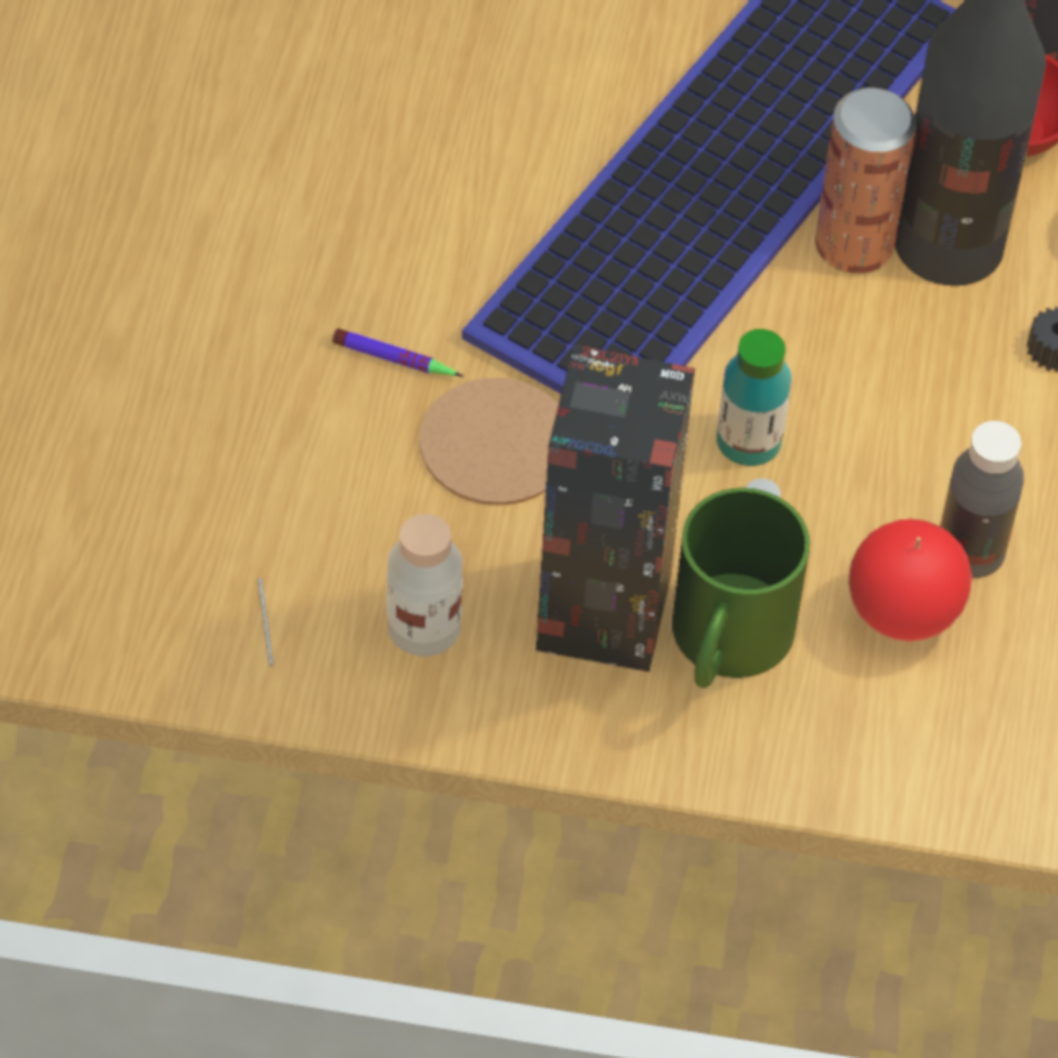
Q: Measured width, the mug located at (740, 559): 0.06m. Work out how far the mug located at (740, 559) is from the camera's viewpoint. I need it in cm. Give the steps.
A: Real size = 6.0 cm (your figure)
Endpoints: (677, 582), (800, 596)
Size in pixels = sqrt((800 - 677)^2 + (596 - 582)^2) = 124 px
Focal length: about 3660 px
Depth = focal length * real size / size in pixels = 3660 * 6.0 / 124 = 177.1 cm
